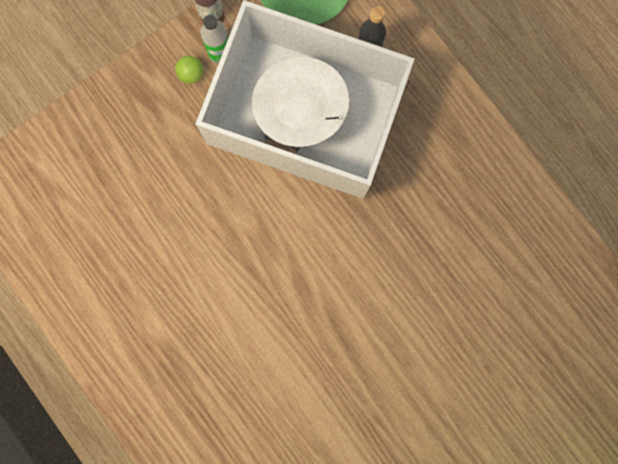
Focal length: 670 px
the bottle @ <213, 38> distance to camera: 5 feet
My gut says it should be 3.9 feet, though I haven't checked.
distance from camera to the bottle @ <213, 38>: 5 feet
